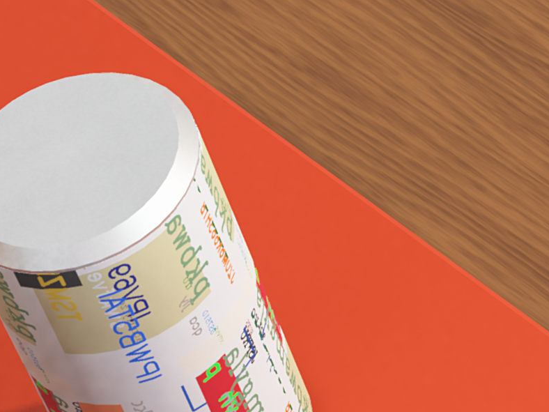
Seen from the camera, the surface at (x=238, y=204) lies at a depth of 103.1 cm.
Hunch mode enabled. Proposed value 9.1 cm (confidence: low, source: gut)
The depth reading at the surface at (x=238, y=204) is 103.1 cm.
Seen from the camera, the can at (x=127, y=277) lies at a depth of 87.3 cm.
